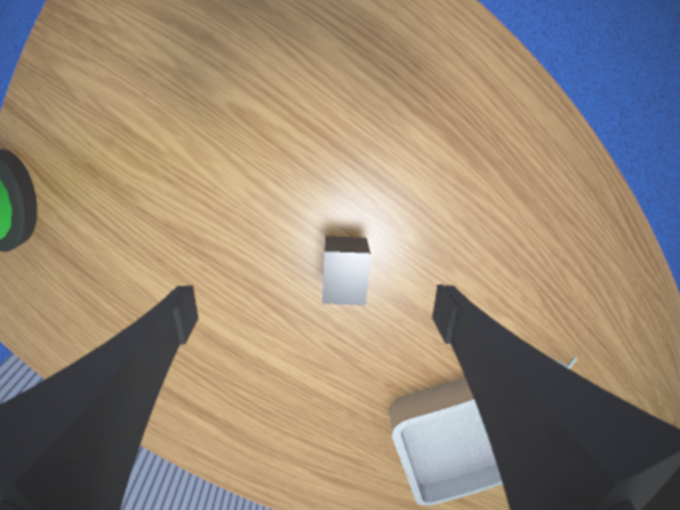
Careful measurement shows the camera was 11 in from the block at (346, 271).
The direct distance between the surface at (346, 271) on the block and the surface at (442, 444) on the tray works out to 12 in.
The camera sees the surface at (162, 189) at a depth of 11 in.
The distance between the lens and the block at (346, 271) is 11 in.
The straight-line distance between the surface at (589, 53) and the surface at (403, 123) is 50 in.
